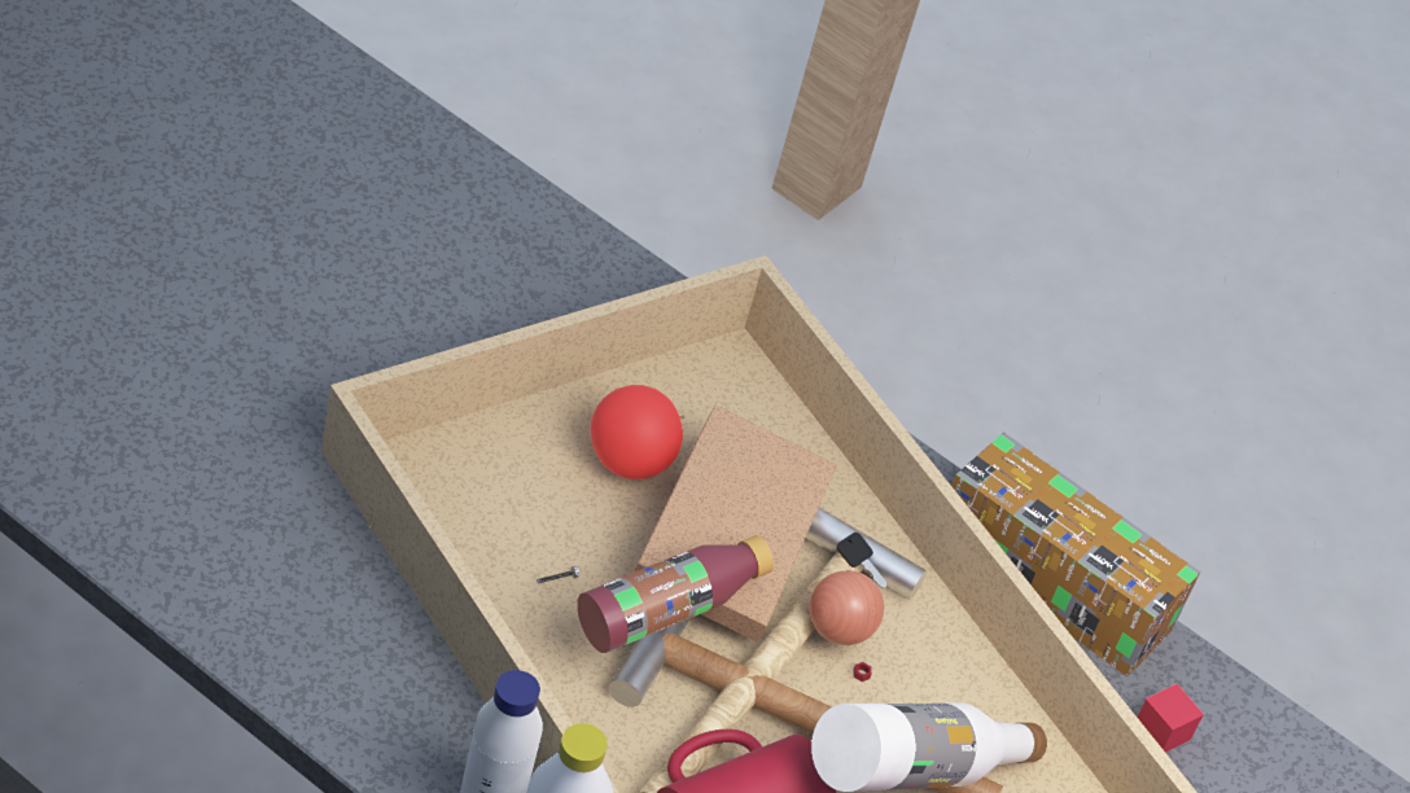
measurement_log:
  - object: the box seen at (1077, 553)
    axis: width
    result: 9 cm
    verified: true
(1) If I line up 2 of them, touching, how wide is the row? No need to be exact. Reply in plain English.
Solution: That would be 18 cm.
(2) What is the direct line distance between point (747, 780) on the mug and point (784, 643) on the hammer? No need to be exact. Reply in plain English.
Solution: I get 18 cm.
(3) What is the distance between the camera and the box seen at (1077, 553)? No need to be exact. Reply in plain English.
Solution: 230 cm from the camera.
